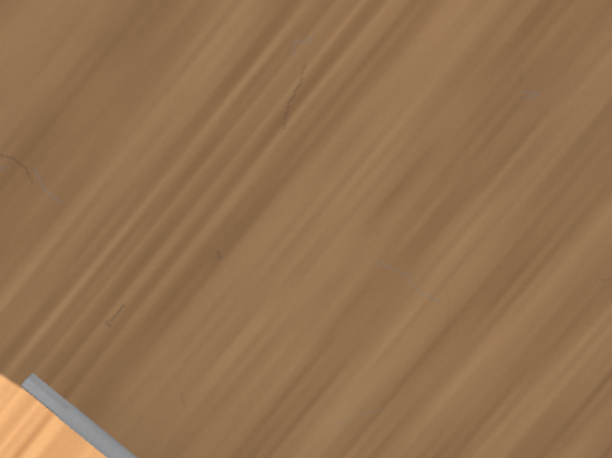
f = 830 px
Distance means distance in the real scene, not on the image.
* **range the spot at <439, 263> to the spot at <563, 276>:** 3 centimeters.
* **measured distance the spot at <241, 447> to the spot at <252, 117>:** 7 centimeters.
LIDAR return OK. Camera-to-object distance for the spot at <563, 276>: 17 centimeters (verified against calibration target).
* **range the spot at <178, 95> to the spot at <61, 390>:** 6 centimeters.
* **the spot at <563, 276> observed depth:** 17 centimeters.
